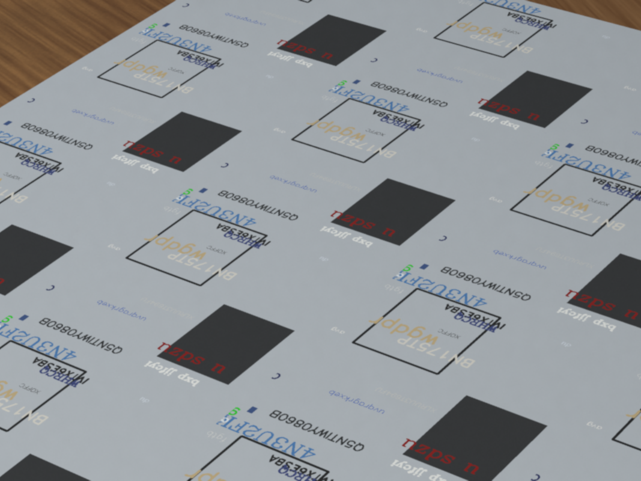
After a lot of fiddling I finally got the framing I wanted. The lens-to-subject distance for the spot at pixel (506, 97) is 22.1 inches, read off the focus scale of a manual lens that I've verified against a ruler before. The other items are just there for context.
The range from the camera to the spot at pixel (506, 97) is 22.1 inches.
